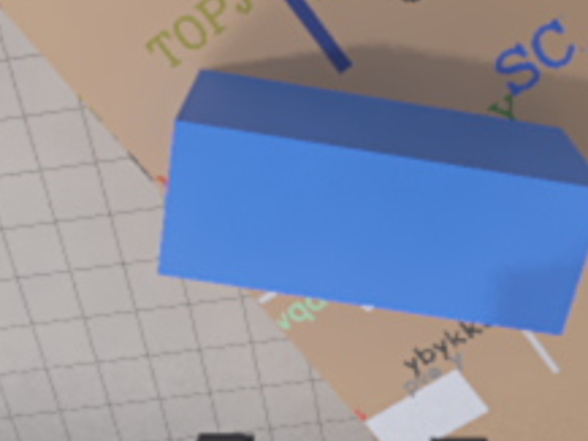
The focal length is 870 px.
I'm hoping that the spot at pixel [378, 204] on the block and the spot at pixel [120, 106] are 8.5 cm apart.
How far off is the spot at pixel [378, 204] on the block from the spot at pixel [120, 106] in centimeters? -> 6.4
